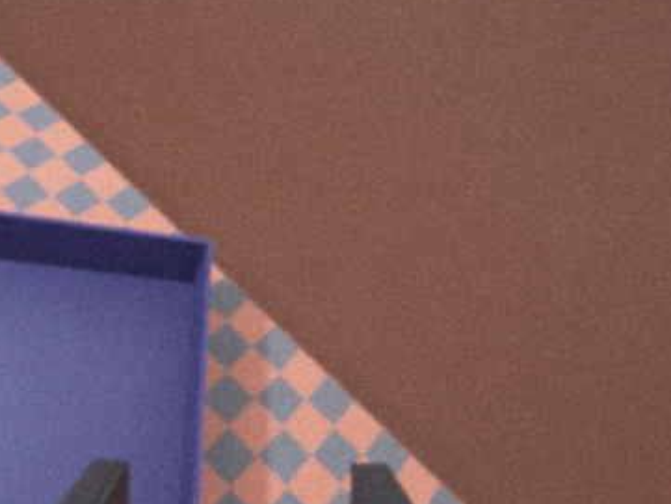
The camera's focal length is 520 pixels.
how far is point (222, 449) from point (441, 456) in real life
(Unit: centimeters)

98.9 cm

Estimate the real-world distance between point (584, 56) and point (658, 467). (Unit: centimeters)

160.1 cm

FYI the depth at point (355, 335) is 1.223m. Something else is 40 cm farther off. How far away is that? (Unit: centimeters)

162.3 cm

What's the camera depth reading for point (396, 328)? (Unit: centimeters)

127.8 cm

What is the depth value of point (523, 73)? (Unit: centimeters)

205.5 cm

